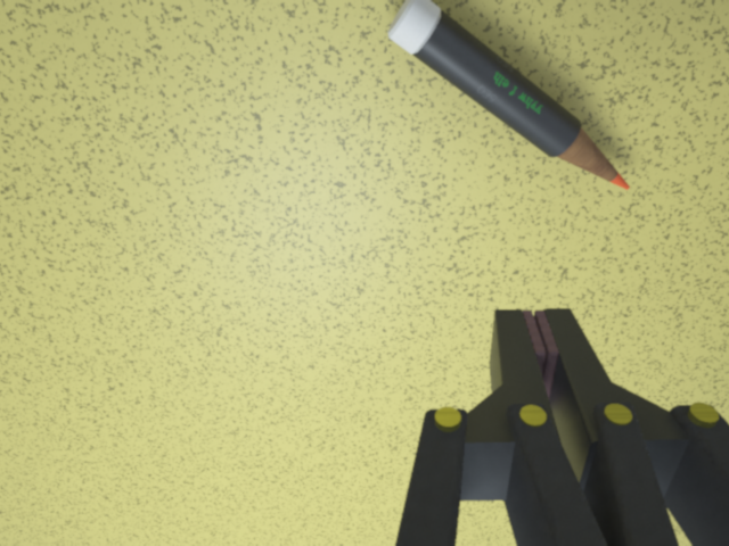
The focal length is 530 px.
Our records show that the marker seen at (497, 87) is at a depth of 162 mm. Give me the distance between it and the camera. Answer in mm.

Depth: 162 millimeters.

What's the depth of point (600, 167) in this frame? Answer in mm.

That's 180 millimeters.

